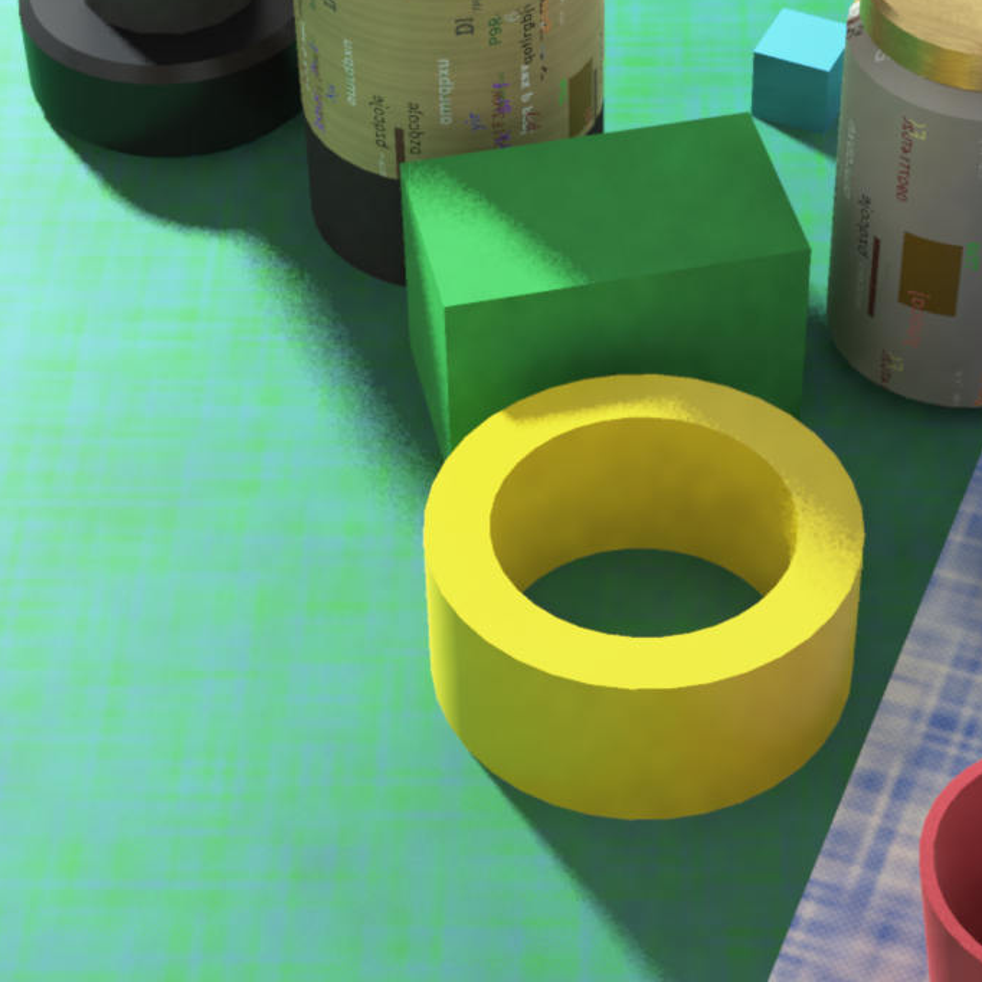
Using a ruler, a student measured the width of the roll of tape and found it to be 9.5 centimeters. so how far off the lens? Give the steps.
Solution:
Real span = 9.5 cm (from the question)
Edge pixels: (428, 596), (858, 596)
Span in pixels = 858 - 428 = 430 px
Focal length ≈ 2970 px
Distance = focal length × real span / span in pixels = 2970 × 9.5 / 430 = 65.6 cm
